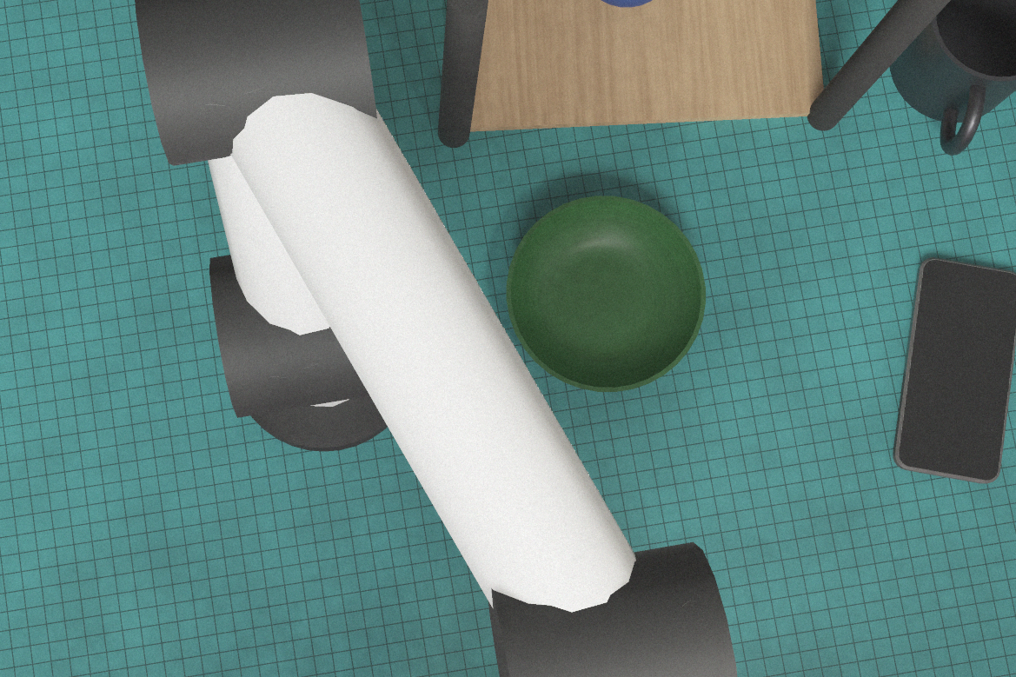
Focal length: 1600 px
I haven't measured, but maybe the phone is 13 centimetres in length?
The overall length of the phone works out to 14 centimetres.
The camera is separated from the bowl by 106 centimetres.
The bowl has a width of 13 centimetres.
